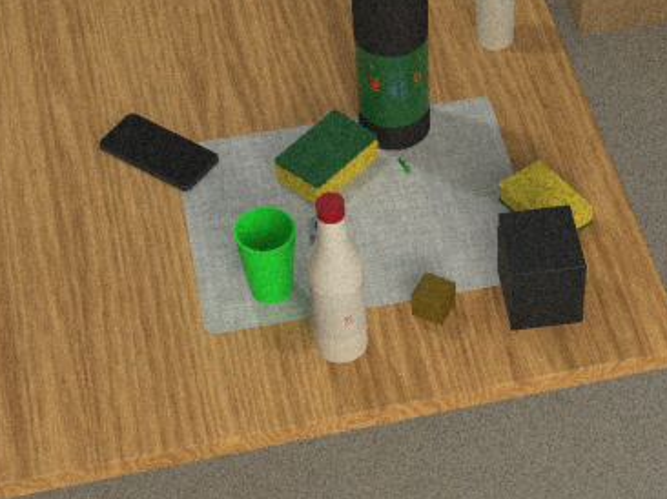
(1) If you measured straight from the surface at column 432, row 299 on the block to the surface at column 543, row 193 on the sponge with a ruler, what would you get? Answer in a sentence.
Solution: They're about 0.21 meters apart.
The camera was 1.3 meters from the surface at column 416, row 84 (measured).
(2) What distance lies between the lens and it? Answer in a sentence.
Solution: That's given as 1.3 meters.
